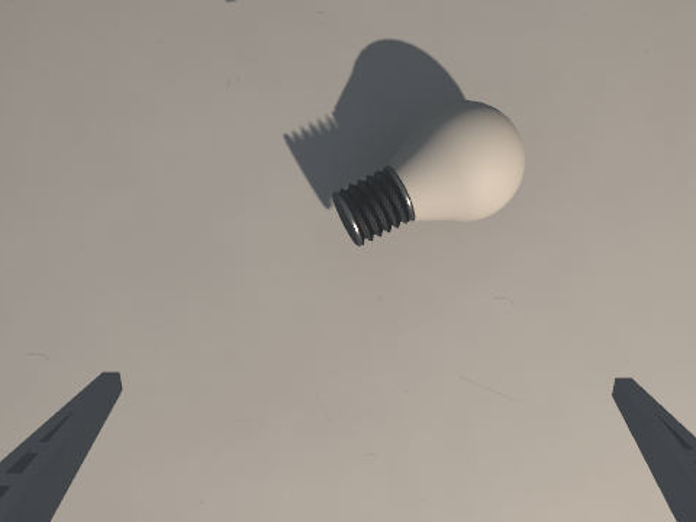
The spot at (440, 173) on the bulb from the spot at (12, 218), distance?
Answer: 18.5 centimetres
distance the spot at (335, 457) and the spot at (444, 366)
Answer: 6.3 centimetres
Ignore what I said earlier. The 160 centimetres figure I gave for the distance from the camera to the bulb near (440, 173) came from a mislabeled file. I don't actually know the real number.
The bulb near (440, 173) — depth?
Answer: 23.7 centimetres
